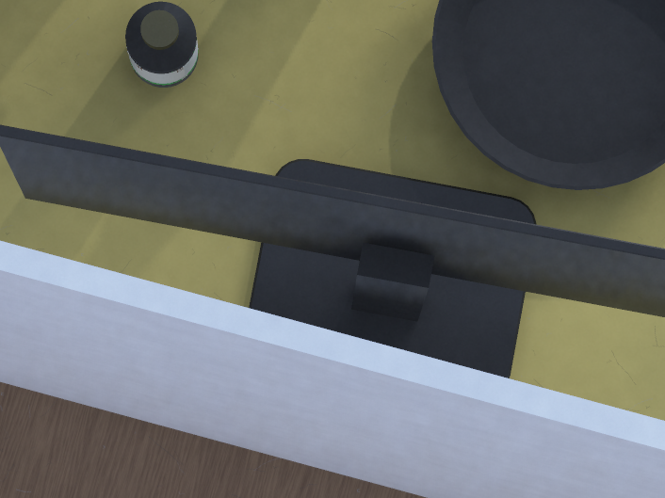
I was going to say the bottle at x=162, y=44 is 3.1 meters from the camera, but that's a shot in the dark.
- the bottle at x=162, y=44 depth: 3.4 meters
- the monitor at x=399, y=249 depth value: 3.3 meters
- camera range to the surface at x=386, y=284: 3.3 meters
